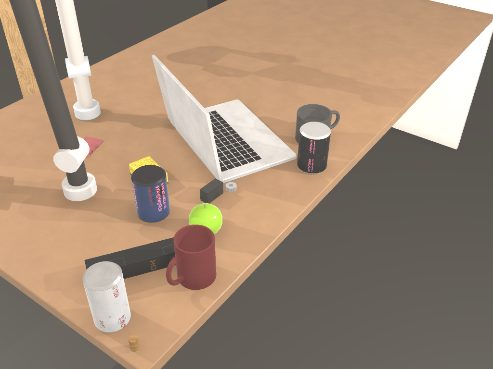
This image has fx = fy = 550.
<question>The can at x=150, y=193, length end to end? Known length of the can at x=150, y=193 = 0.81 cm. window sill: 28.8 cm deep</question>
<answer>About 12.4 cm, going by the photo. Is 0.81 cm a typo?</answer>
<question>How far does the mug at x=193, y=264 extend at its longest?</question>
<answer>12.4 cm</answer>
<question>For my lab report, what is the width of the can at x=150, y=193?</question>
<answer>7.2 cm</answer>
